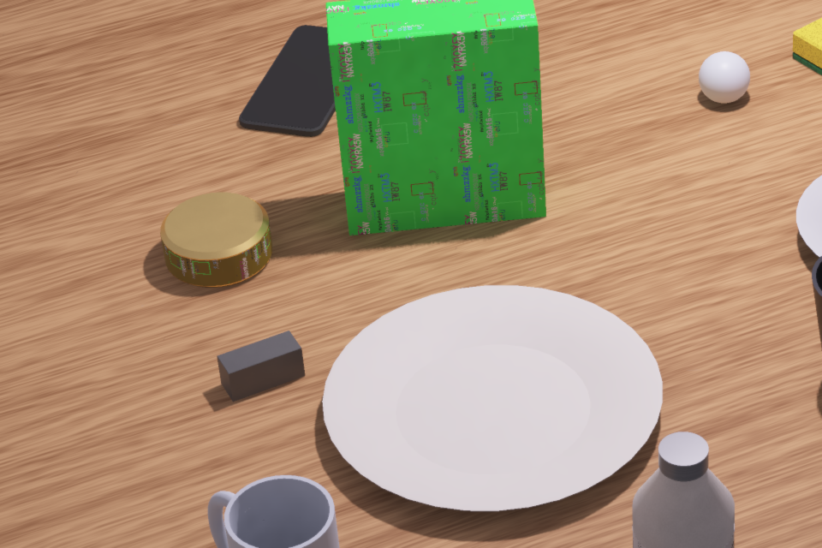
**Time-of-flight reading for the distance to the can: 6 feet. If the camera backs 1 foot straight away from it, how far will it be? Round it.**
7 feet

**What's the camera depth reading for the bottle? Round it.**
5 feet

